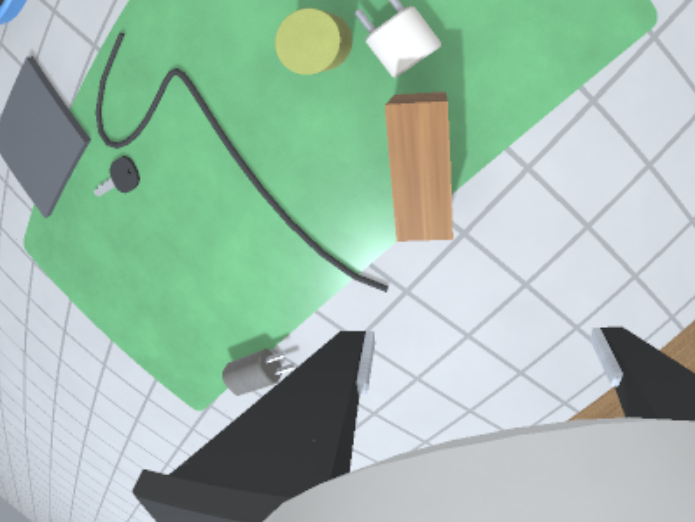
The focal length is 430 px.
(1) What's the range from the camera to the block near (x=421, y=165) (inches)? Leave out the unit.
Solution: 8
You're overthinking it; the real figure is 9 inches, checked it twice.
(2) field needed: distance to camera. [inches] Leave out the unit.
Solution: 9
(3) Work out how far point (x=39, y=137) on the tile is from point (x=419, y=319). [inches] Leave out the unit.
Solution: 15
